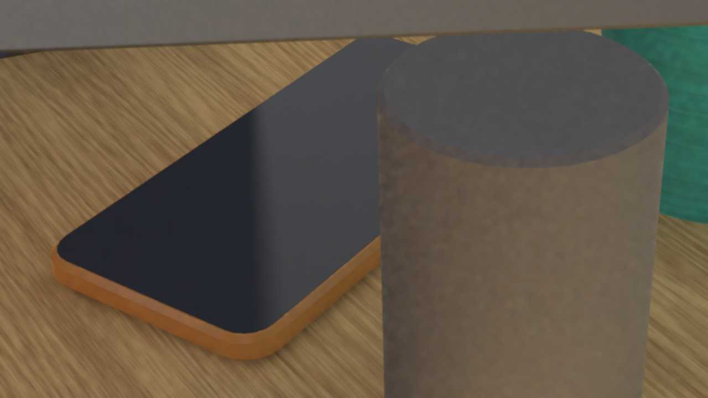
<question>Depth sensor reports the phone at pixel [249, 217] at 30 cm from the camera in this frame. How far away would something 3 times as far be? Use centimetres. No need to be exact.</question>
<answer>90 cm</answer>
